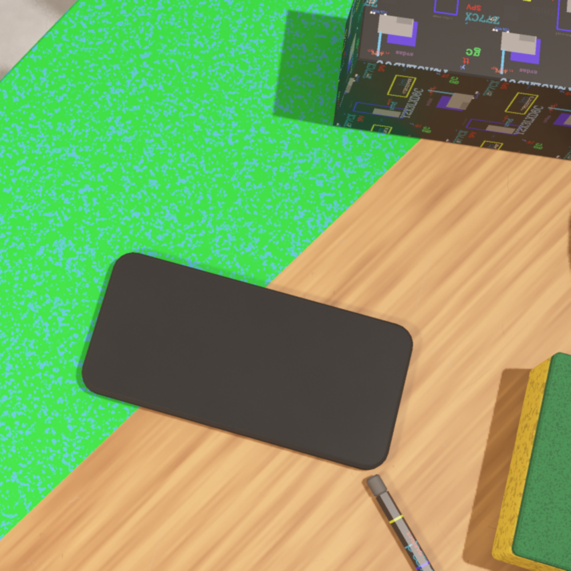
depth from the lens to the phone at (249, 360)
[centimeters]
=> 57.8 centimeters.
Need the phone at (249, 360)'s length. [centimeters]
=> 15.3 centimeters.
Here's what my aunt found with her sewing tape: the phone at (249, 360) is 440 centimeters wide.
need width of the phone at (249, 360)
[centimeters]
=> Roughly 7.4 centimeters. The 440 centimeters figure must have the wrong number or unit.
